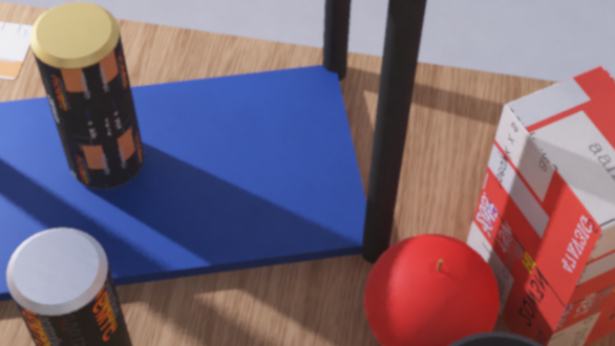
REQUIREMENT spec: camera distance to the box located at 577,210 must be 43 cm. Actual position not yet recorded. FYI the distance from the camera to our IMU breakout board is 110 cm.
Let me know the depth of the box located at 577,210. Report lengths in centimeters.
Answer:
approx. 54.2 centimetres
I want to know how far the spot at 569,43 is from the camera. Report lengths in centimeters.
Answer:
approx. 198.1 centimetres
